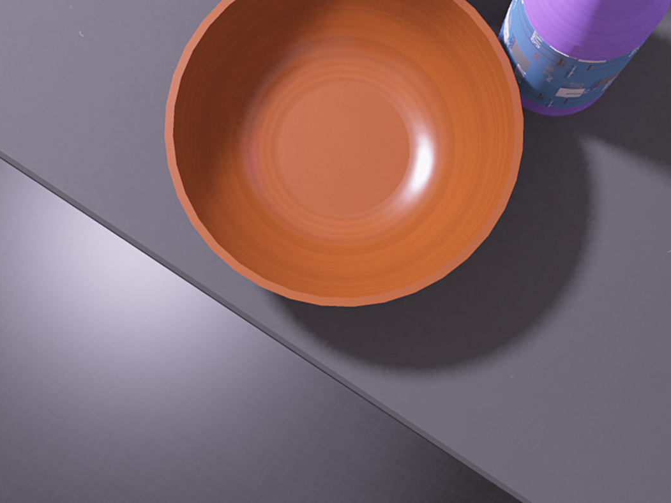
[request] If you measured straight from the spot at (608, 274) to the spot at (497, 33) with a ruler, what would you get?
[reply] About 0.11 m.
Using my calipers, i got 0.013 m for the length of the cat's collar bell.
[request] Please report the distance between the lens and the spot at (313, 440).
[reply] About 1.32 m.
